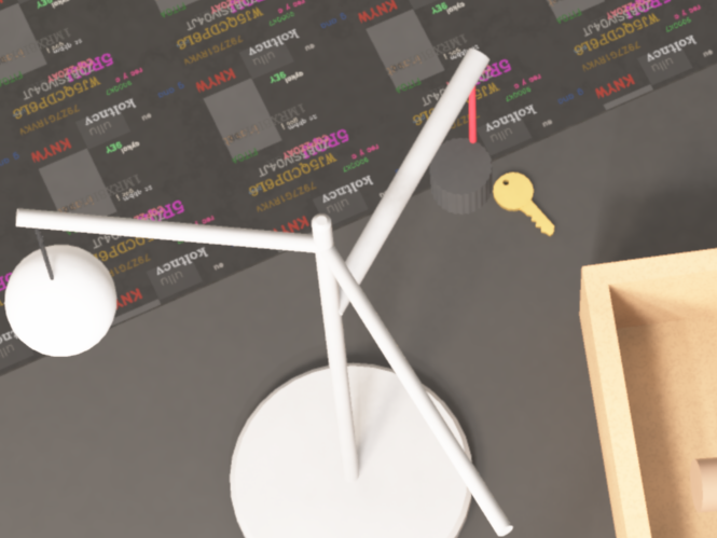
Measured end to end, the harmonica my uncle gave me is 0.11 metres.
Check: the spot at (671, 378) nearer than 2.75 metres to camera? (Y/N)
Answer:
Y
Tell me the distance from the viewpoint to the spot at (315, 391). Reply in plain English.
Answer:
The spot at (315, 391) sits 2.15 metres from the camera.
